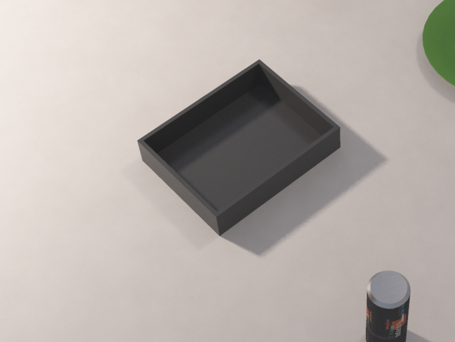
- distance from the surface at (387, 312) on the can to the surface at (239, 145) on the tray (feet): 1.4
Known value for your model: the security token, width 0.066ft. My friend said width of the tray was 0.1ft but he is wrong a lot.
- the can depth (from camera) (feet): 4.2
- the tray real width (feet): 0.8
